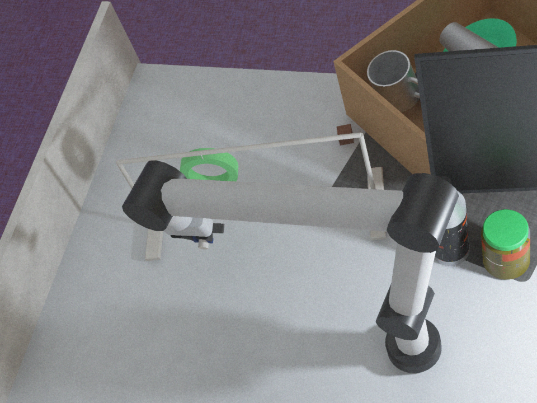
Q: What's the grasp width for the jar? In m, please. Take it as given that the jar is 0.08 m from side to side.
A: 0.08 m
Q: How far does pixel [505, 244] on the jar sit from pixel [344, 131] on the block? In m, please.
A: 0.45 m
